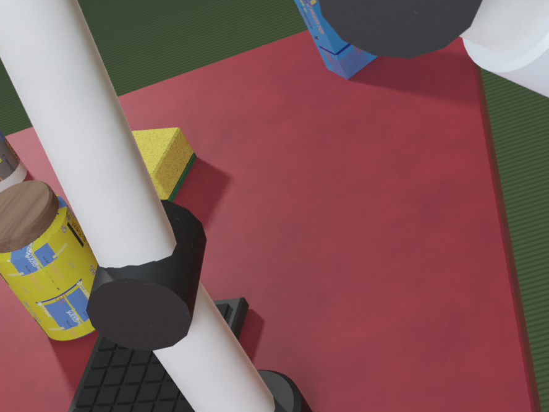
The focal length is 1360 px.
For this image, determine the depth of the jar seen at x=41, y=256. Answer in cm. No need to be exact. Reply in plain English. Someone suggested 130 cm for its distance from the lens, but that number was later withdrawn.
It's 108 cm away.
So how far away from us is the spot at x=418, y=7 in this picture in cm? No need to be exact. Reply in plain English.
I'd estimate 54 cm.
